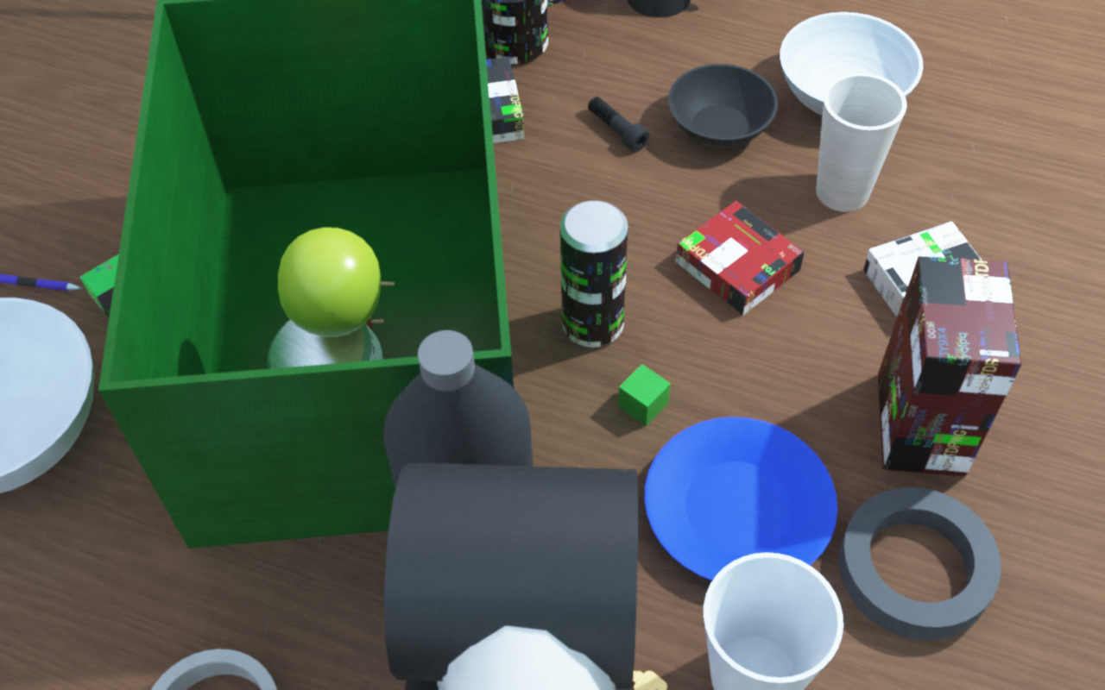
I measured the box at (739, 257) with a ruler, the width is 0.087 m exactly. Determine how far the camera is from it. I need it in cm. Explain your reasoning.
Real size ~ 8.7 cm (given)
Opposite edges: (701, 226), (778, 287)
Apparent size = sqrt((778 - 701)**2 + (287 - 226)**2) = 98 px
Focal length ~ 1250 px
Distance = focal length * real size / apparent size = 1250 * 8.7 / 98 = 111.0 cm
